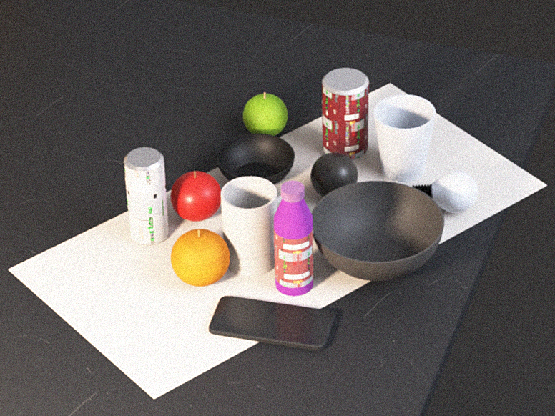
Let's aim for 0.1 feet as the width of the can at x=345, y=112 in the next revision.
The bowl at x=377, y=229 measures 0.6 feet across.
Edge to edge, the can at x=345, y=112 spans 0.2 feet.
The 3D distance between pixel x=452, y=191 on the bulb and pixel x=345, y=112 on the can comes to 0.7 feet.
